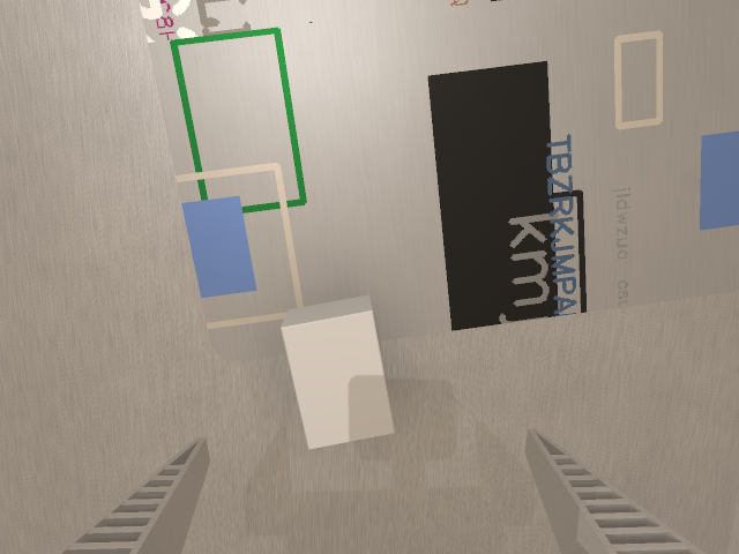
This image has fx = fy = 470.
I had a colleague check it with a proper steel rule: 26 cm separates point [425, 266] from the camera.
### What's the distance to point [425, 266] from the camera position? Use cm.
26

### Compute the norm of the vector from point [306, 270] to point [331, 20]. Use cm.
12.8

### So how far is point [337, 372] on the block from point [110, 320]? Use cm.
13.1

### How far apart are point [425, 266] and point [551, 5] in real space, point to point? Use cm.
14.7

